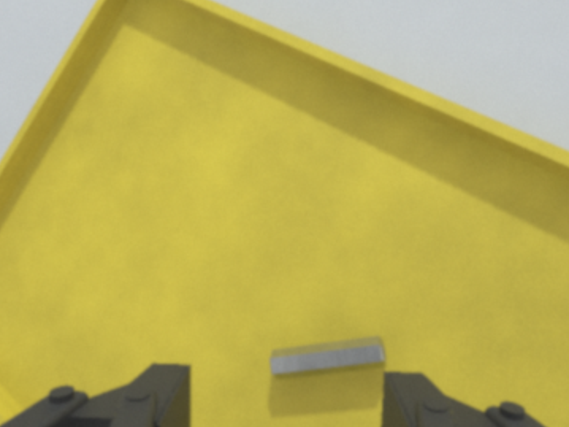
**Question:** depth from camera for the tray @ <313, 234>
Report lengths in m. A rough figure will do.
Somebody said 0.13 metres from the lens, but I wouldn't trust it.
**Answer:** 0.15

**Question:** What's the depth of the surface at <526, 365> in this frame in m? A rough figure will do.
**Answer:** 0.13

